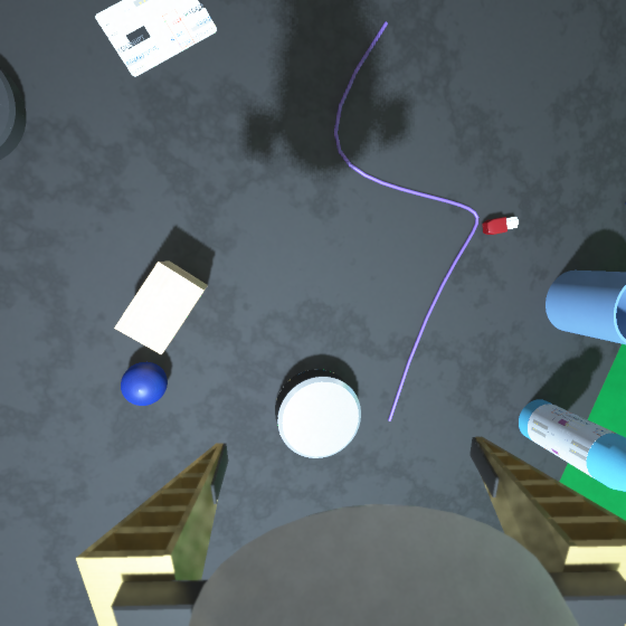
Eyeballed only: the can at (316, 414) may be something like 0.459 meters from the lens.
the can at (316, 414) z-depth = 0.384 meters.
